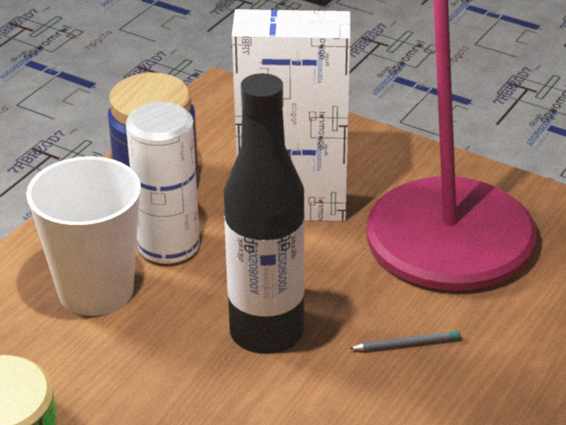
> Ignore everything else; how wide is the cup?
Around 0.076 m.
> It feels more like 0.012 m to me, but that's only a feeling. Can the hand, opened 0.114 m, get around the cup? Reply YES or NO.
YES.
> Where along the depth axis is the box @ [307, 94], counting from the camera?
Around 1.171 m.
